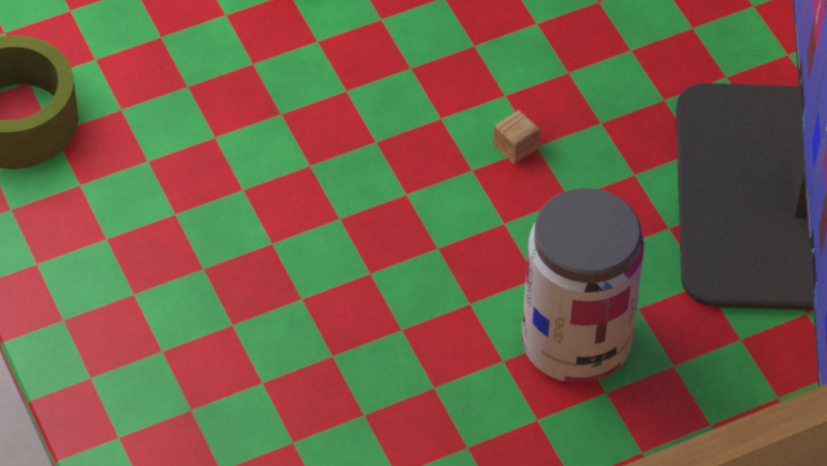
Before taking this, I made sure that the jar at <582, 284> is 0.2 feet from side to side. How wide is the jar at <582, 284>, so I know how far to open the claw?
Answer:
0.2 feet
